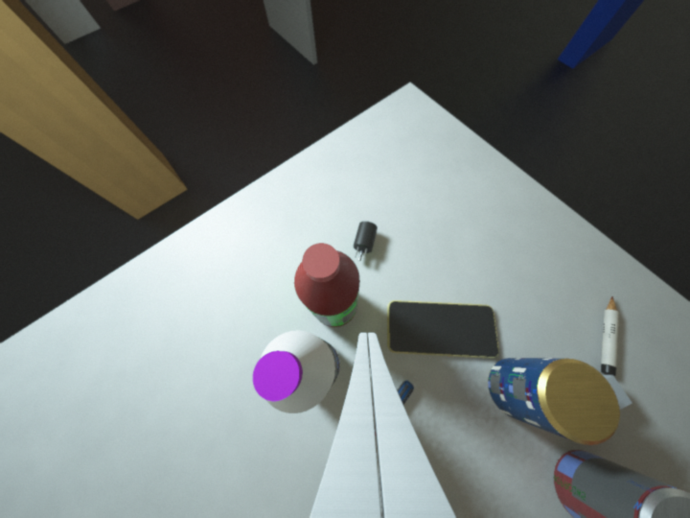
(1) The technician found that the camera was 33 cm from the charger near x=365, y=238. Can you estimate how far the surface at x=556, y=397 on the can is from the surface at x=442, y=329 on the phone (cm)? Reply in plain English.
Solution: It comes to 11.6 cm.
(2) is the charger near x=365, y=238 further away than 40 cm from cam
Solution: No.
